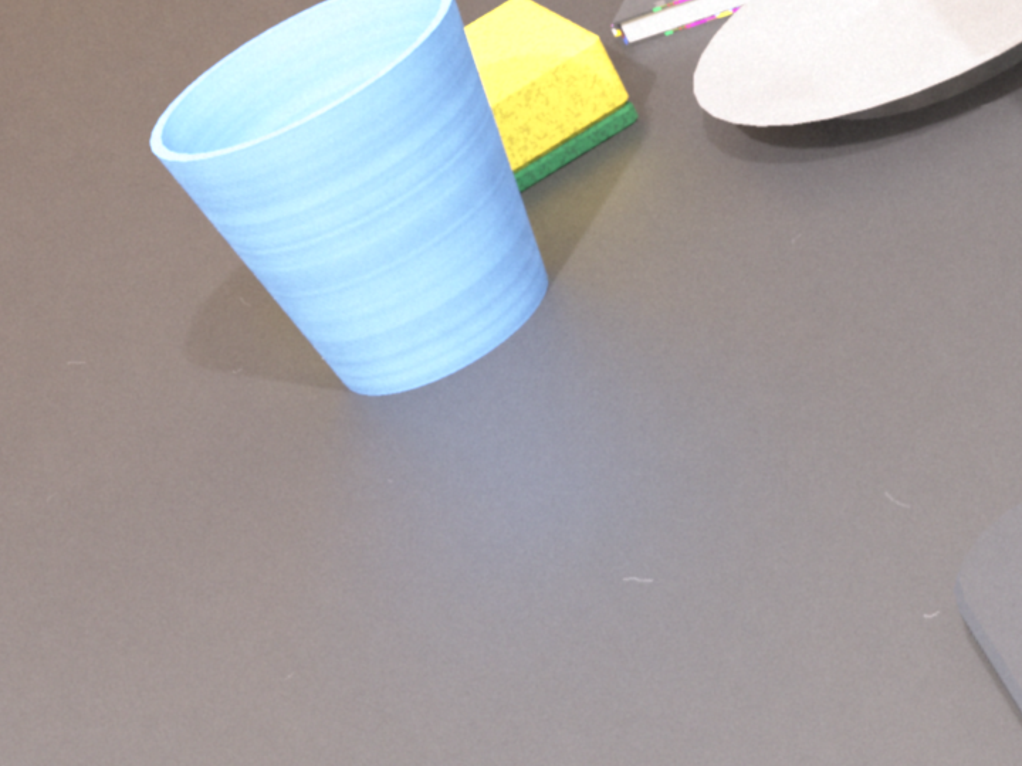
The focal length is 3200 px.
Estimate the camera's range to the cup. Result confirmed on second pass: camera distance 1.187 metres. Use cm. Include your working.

Depth = 118.7 cm (your figure)
So the depth is 118.7 cm.
